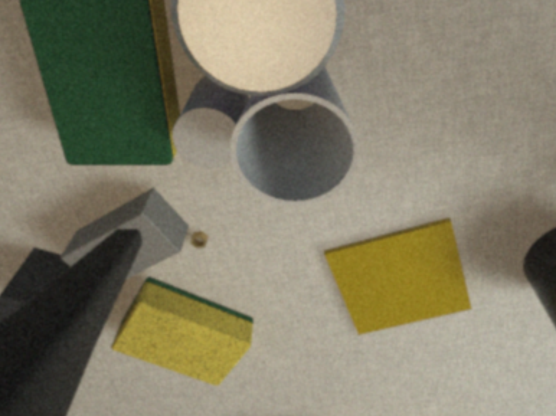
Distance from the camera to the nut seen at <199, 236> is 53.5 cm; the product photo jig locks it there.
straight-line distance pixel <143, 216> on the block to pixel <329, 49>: 28.3 cm.
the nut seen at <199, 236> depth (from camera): 53.5 cm.
